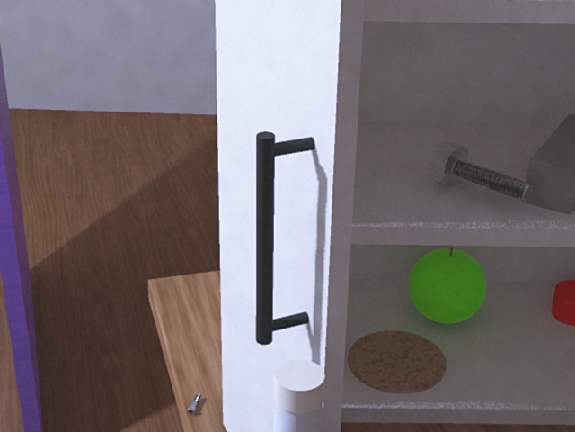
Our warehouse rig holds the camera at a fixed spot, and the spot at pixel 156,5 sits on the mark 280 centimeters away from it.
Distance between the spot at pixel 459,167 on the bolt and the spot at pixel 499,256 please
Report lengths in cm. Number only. 20.4
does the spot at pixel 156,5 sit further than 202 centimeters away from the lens yes
